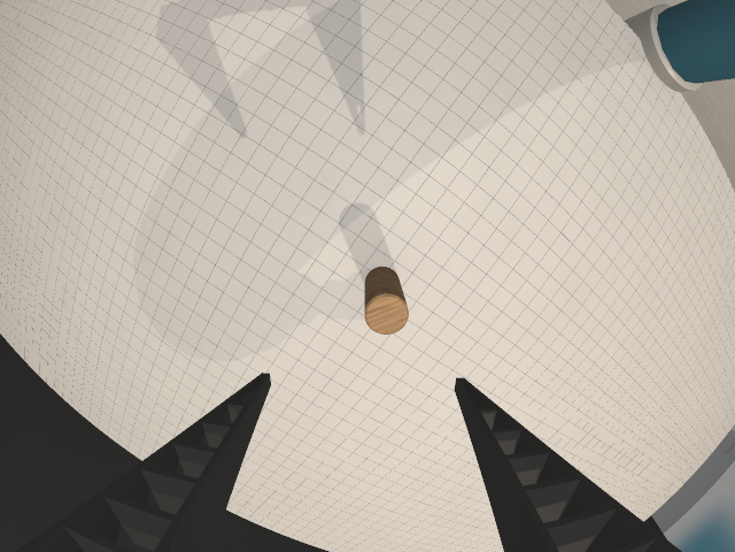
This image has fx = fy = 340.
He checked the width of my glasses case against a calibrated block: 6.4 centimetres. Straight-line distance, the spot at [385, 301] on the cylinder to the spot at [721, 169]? 41 centimetres
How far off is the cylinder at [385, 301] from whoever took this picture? 19.6 centimetres
